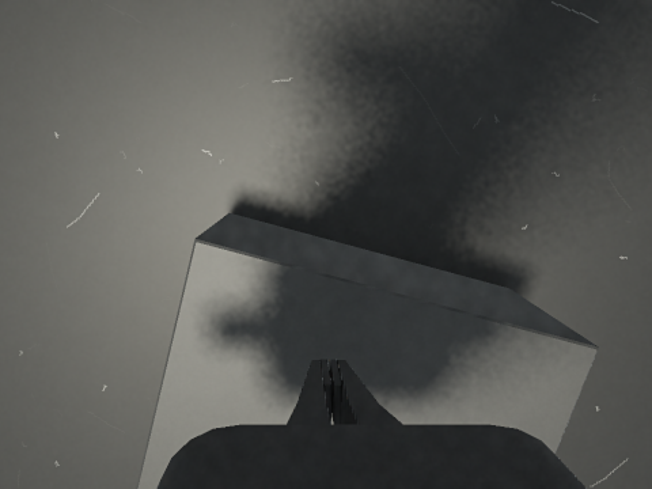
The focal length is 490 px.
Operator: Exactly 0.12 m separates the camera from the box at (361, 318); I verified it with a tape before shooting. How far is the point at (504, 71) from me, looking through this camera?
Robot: 0.16 m.
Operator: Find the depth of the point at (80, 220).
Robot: 0.17 m.
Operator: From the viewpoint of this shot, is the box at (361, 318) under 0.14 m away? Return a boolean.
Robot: True
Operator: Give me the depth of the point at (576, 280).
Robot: 0.18 m.
